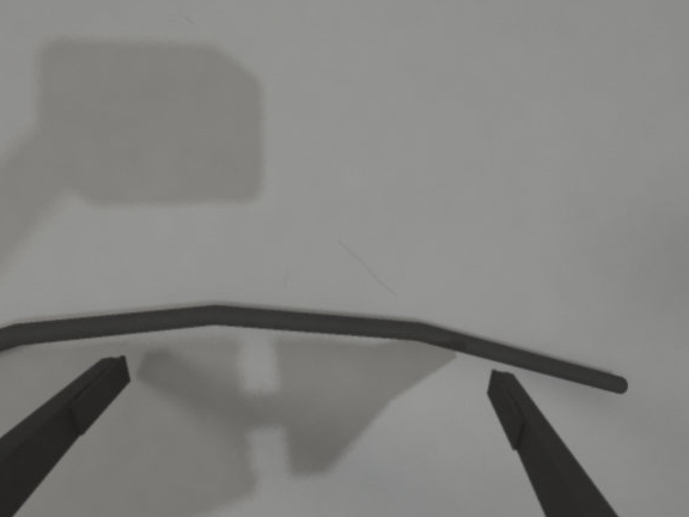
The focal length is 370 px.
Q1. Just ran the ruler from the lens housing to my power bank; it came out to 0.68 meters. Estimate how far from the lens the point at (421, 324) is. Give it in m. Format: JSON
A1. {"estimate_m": 0.104}

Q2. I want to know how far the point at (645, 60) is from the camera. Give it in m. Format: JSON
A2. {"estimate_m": 0.125}

